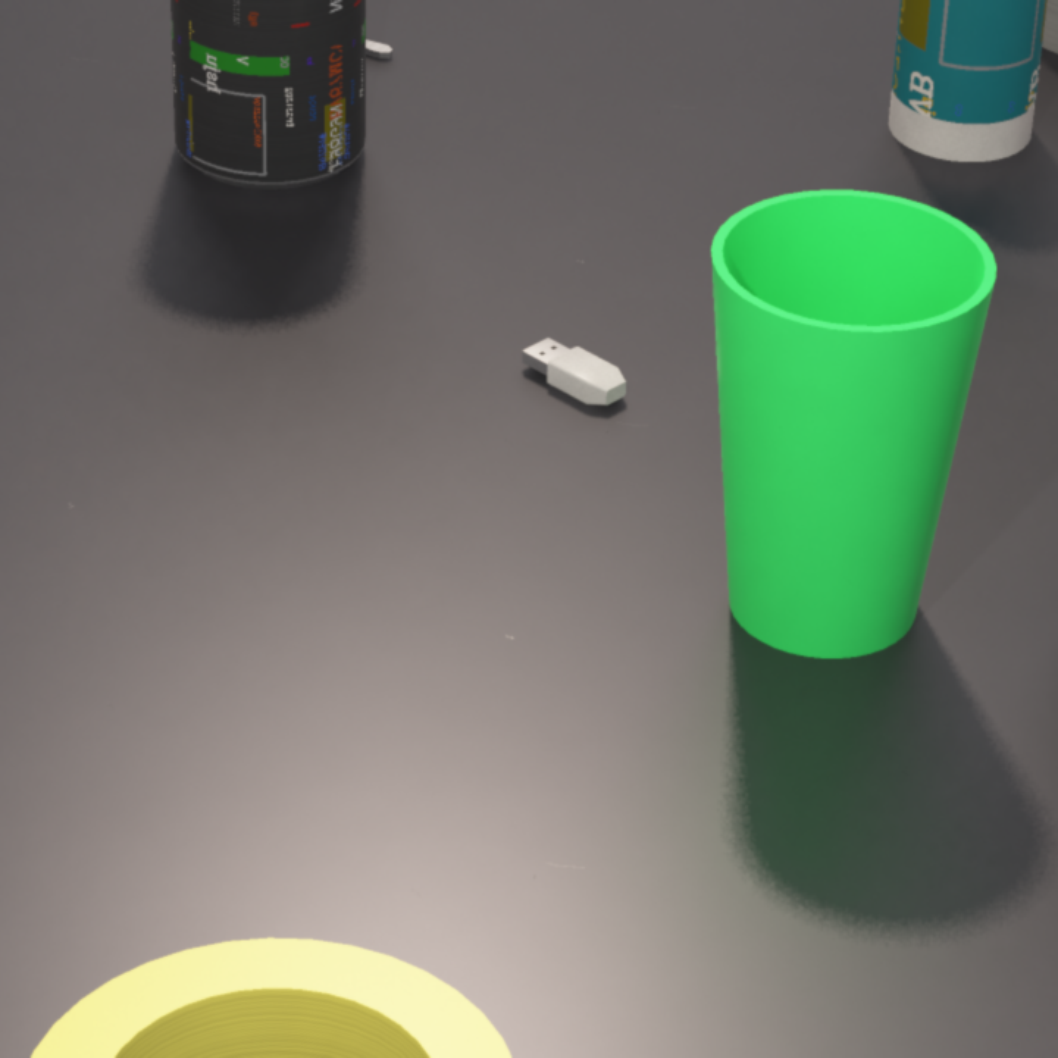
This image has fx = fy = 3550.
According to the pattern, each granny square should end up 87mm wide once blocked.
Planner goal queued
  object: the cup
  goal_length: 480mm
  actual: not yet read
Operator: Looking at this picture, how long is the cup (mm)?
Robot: ~130mm
